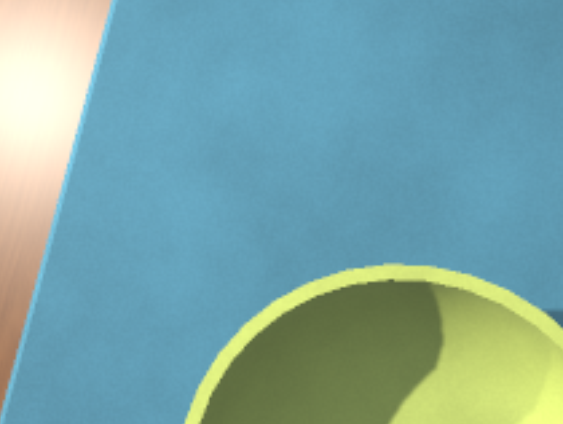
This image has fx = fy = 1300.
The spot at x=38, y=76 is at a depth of 111 cm.
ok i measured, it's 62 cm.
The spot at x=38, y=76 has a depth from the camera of 62 cm.
